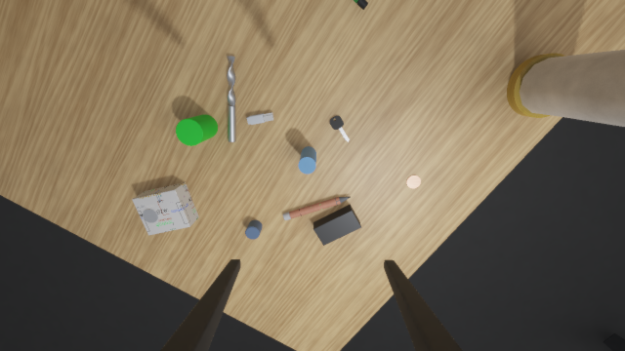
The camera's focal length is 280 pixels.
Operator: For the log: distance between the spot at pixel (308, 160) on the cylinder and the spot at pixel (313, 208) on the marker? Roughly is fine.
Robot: 12 cm
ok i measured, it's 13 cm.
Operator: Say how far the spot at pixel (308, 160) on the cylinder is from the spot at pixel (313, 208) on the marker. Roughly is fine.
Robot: 13 cm
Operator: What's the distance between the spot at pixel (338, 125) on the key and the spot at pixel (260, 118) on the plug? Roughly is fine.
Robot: 14 cm
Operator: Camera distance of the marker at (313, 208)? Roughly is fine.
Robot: 53 cm
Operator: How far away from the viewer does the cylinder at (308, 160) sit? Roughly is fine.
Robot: 43 cm
